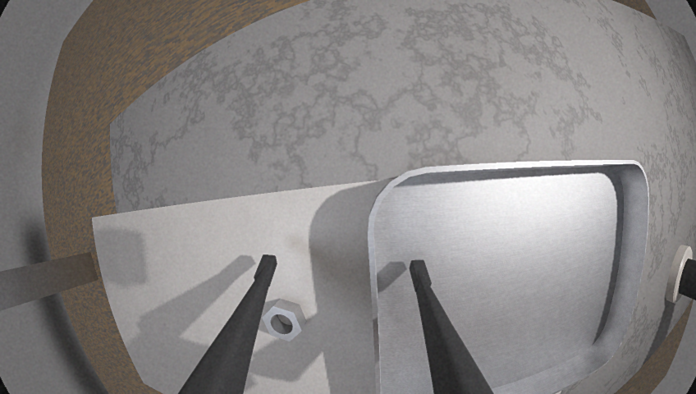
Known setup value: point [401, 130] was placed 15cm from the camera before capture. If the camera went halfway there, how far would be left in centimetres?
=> 7.5cm
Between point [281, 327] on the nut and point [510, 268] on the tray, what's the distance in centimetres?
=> About 16.9cm
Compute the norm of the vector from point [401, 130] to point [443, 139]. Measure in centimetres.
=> About 2.8cm
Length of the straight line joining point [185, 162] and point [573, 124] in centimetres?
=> About 32.2cm
